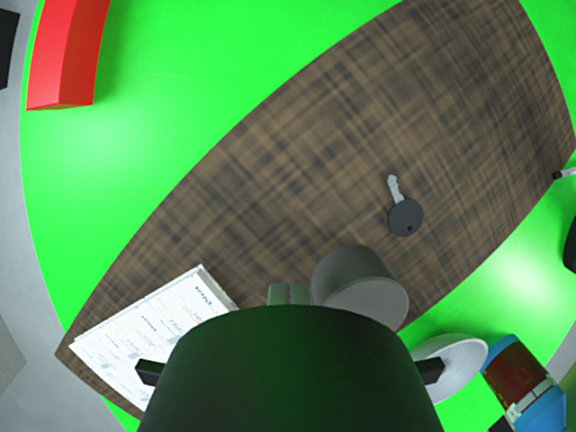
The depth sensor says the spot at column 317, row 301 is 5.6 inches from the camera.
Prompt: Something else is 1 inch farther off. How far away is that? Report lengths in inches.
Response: 6.6 inches

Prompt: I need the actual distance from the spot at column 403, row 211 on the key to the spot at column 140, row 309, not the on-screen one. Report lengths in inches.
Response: 7.9 inches

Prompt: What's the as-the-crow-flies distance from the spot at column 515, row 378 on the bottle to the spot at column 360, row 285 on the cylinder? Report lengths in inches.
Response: 9.9 inches

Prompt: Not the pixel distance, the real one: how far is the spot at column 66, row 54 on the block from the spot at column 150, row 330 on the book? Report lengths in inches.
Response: 8 inches

